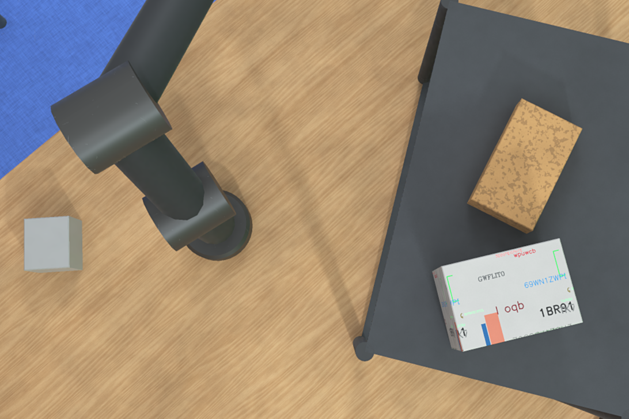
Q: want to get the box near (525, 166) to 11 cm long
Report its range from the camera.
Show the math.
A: Physical size ≈ 10.8 cm
Opposite edges: (498, 219), (551, 113)
Size in pixels = √((551 − 498)² + (219 − 113)²) = 119 px
Focal length ≈ 810 px
Depth = focal length × physical size / size in pixels = 810 × 10.8 / 119 = 73.5 cm
